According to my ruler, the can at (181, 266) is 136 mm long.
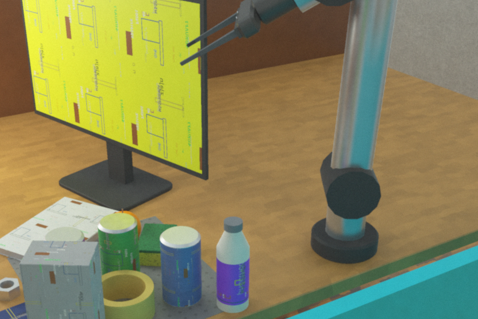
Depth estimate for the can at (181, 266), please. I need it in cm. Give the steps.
Actual size ≈ 13.6 cm (given)
Edges: (180, 226), (182, 307)
Apparent size = √((182 − 180)² + (307 − 226)²) = 81 px
Focal length ≈ 700 px
Distance = focal length × actual size ÷ apparent size = 700 × 13.6 ÷ 81 = 117.5 cm
